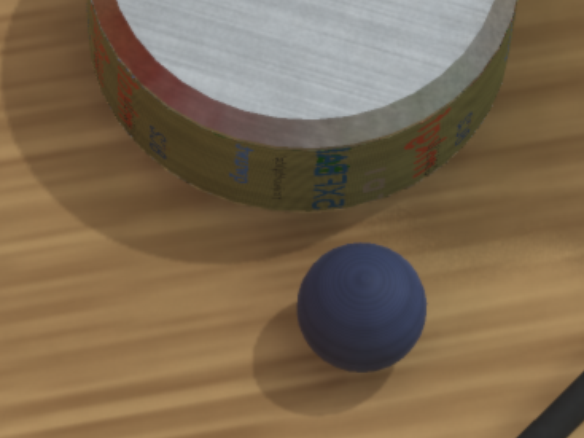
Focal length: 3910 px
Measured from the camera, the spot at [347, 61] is 74.8 cm away.
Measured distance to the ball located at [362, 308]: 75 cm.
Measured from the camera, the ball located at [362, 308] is 75 cm away.
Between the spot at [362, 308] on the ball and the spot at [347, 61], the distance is 4.9 cm.
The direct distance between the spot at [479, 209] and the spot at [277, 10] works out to 6 cm.
